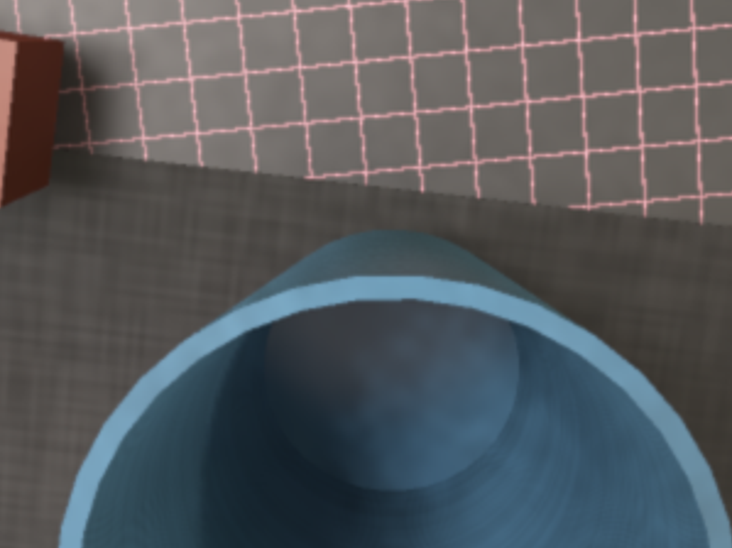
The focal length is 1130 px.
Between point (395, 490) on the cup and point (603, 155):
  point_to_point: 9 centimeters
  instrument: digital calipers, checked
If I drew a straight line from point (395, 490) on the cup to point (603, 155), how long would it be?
9 centimeters
